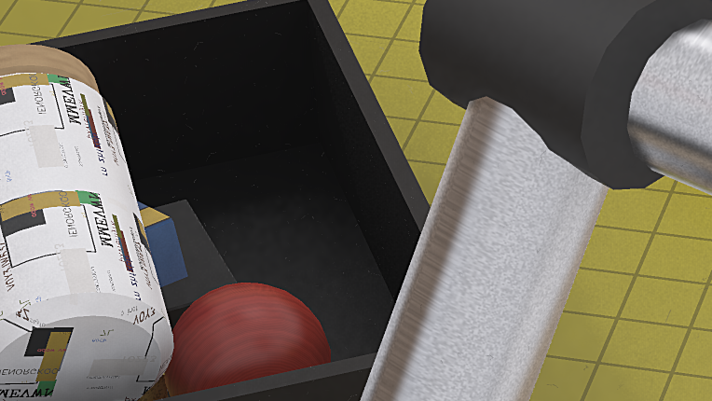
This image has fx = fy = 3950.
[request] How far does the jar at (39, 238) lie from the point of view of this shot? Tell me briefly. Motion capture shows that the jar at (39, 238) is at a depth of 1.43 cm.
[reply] I think there's been a mix-up: it looks like 1.43 metres, not 1.43 cm.
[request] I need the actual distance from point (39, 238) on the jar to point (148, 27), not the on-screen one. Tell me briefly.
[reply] It's about 0.22 metres.
